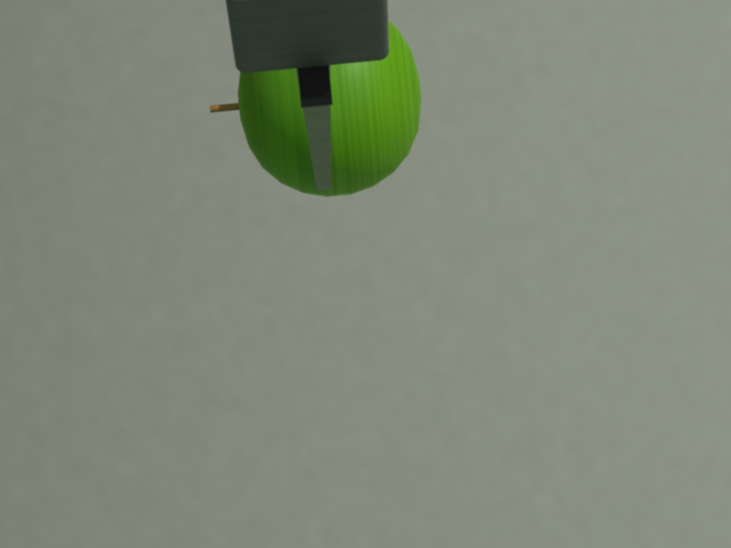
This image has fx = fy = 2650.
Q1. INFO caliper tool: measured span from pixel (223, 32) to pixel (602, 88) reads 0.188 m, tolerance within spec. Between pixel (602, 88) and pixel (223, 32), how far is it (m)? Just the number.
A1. 0.188

